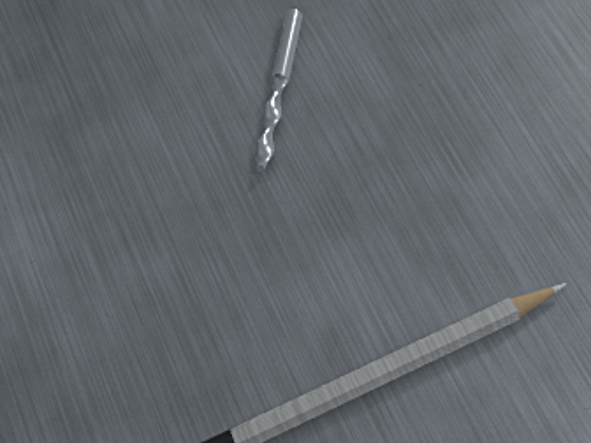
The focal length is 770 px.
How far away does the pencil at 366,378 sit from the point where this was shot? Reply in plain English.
It's 10.2 inches away.
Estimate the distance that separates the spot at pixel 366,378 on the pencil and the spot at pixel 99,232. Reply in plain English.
Around 4.7 inches.
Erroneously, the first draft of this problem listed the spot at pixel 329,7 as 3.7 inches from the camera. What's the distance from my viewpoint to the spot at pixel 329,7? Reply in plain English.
The camera is 13.3 inches from the spot at pixel 329,7.
